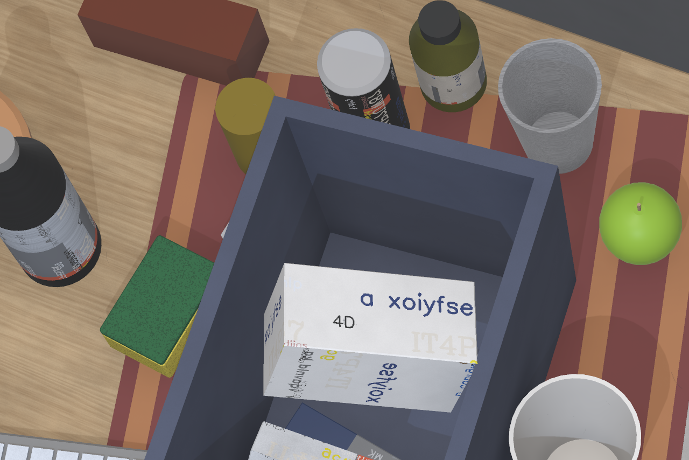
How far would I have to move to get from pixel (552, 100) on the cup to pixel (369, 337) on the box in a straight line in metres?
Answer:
Between pixel (552, 100) on the cup and pixel (369, 337) on the box, the distance is 0.36 metres.
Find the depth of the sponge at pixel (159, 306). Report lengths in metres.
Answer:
The distance from the camera to the sponge at pixel (159, 306) is 1.98 metres.
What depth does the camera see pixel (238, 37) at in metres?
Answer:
Pixel (238, 37) is at a depth of 2.02 metres.
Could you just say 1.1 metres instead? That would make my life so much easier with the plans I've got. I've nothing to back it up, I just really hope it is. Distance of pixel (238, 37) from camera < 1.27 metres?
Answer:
No.
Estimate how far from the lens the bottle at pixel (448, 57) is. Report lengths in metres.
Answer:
The bottle at pixel (448, 57) has a depth from the camera of 1.96 metres.
